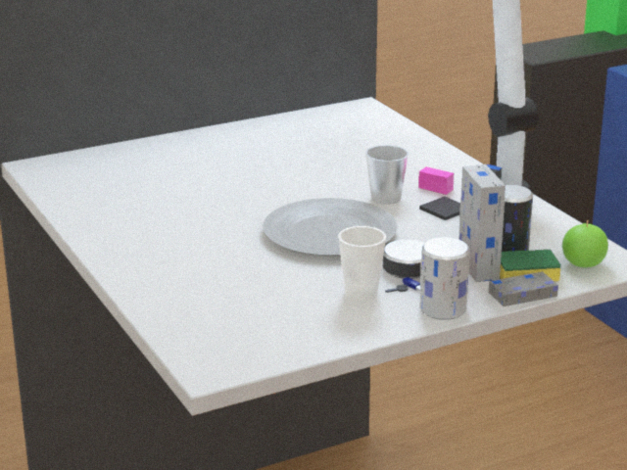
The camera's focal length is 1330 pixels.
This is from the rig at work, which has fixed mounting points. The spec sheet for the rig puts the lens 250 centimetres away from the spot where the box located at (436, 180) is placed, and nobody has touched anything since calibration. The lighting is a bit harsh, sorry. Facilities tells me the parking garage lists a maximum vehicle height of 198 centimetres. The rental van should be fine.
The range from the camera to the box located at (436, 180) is 250 centimetres.
